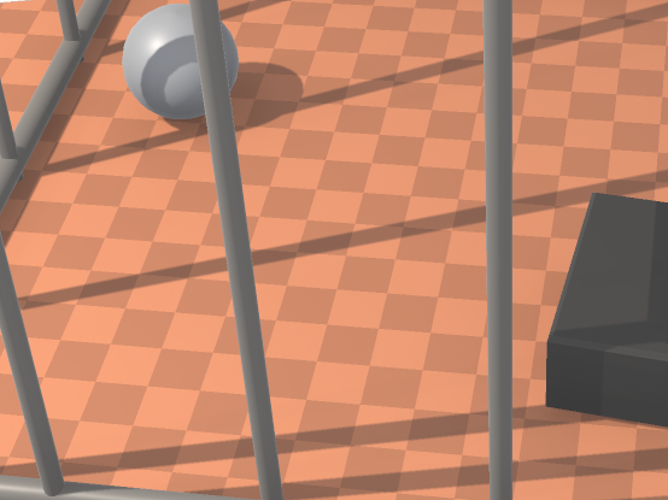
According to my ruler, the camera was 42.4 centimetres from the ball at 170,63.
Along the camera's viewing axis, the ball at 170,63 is 42.4 centimetres out.
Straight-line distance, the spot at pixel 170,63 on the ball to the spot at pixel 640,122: 11.8 centimetres.
